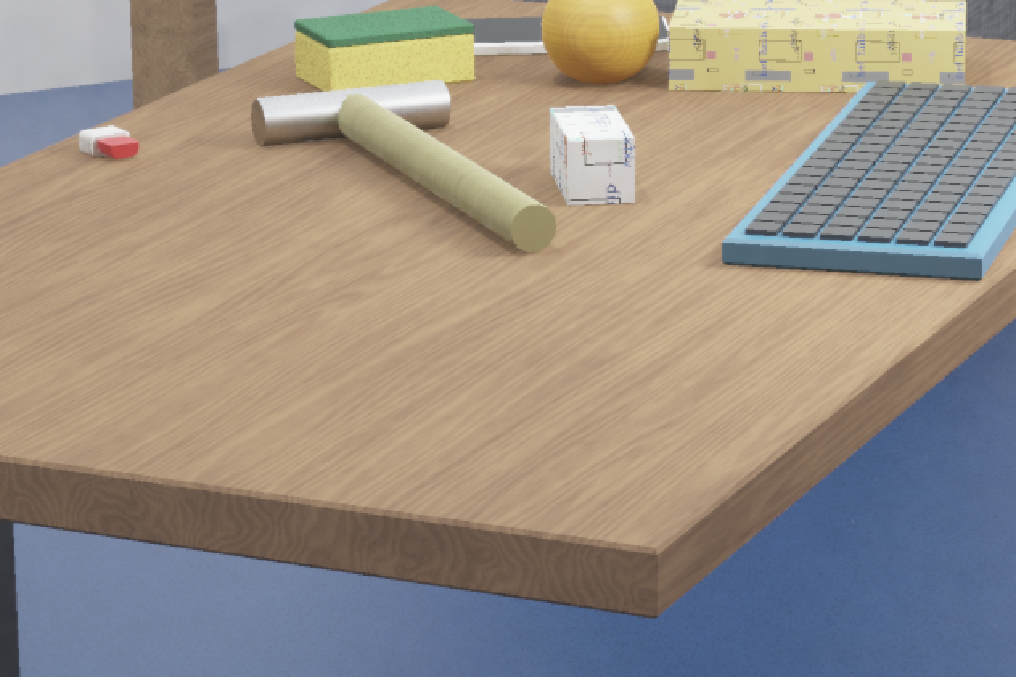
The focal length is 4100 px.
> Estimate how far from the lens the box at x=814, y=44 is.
roughly 2.39 m
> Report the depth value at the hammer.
roughly 2.2 m
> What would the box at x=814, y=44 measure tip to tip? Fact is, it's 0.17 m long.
0.17 m
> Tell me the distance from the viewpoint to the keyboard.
roughly 2.1 m
